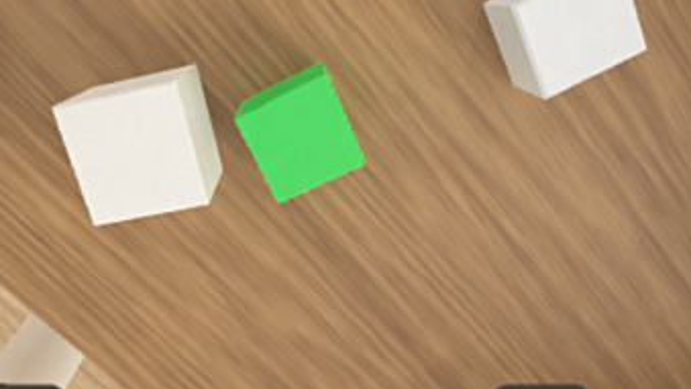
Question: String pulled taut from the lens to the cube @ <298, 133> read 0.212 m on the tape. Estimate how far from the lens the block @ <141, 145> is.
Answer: Depth: 0.199 m.

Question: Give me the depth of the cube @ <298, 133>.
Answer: Depth: 0.212 m.

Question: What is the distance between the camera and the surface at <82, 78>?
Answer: The camera is 0.233 m from the surface at <82, 78>.

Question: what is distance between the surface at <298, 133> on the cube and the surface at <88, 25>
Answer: 0.099 m

